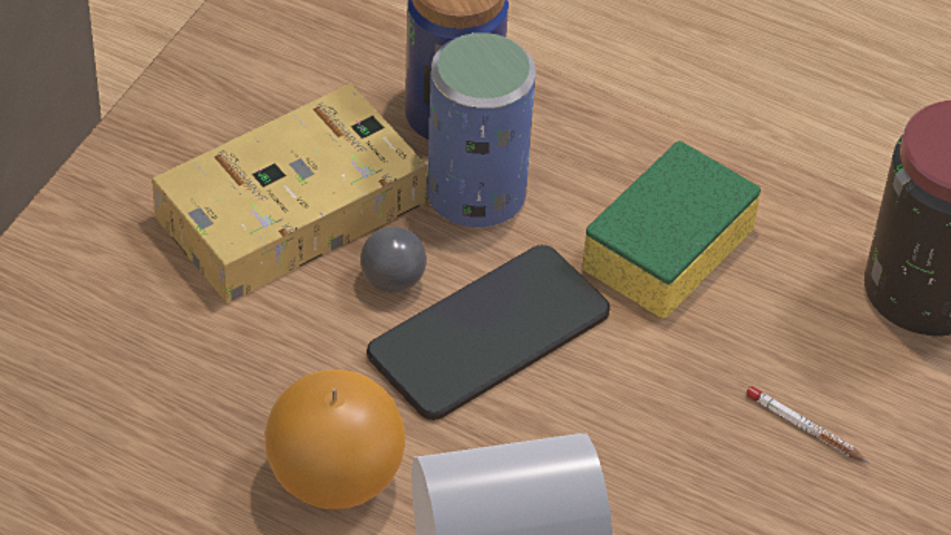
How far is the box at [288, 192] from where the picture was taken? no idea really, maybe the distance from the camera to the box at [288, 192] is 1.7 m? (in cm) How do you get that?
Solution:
Real size: about 9.7 cm
Edges: (258, 128), (323, 255)
Size in pixels = sqrt((323 - 258)^2 + (255 - 128)^2) = 143 px
Focal length: about 2600 px
Depth = focal length * real size / size in pixels = 2600 * 9.7 / 143 = 176.4 cm
